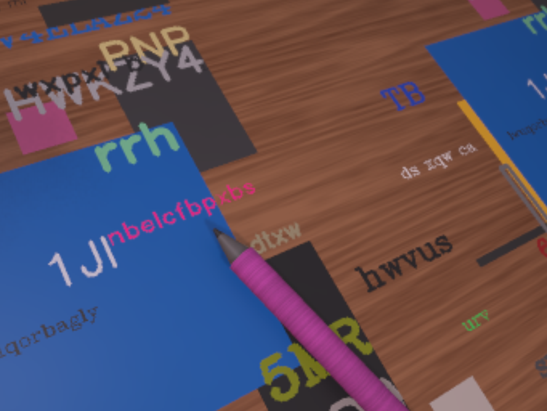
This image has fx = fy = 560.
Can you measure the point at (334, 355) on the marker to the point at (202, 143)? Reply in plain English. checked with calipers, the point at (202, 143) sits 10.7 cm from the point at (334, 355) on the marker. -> The point at (334, 355) on the marker and the point at (202, 143) are 10.7 cm apart.
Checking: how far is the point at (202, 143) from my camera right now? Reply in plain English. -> The point at (202, 143) has a depth from the camera of 24.9 cm.
